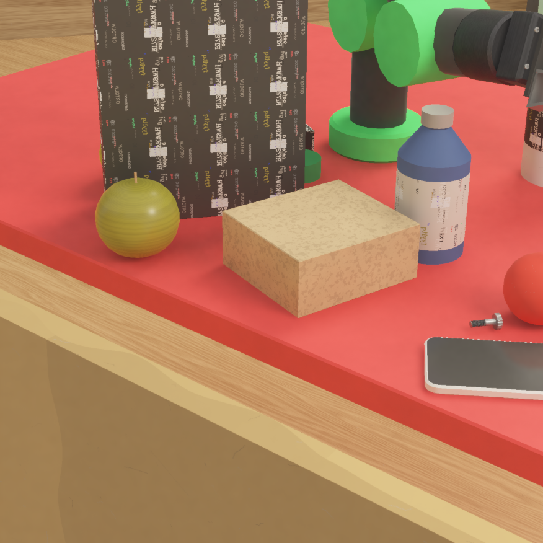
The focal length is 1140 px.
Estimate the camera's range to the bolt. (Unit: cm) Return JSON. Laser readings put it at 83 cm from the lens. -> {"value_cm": 83}
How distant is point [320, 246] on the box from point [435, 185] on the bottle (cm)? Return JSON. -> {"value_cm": 11.4}
